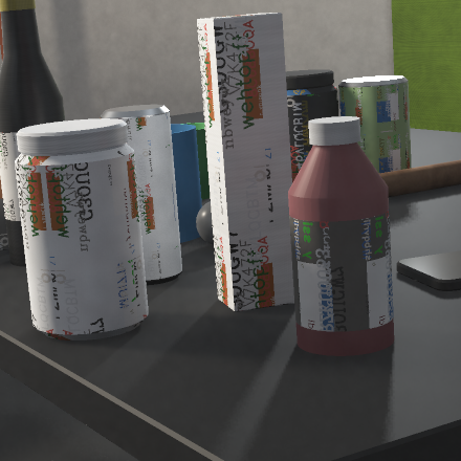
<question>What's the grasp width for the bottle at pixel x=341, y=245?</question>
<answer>About 5.7 cm across.</answer>
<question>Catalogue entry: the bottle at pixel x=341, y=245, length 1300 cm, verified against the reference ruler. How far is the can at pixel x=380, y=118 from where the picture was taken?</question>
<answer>Maybe 121.7 cm.</answer>
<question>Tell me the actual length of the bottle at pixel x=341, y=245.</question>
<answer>I think there's been a mix-up: it looks like 13.9 cm, not 1300 cm.</answer>
